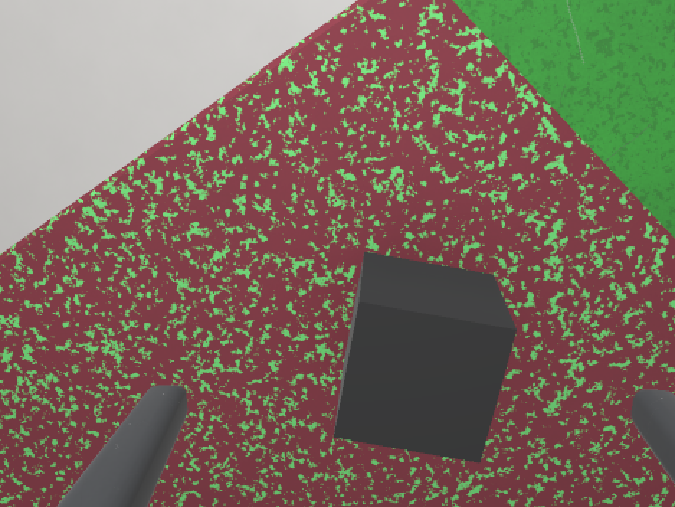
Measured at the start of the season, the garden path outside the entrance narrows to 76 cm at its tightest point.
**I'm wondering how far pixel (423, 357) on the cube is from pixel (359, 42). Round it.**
Roughly 10 cm.

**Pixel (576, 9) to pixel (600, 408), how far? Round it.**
Roughly 13 cm.

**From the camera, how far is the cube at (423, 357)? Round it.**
Roughly 19 cm.

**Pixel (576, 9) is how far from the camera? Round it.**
Roughly 20 cm.

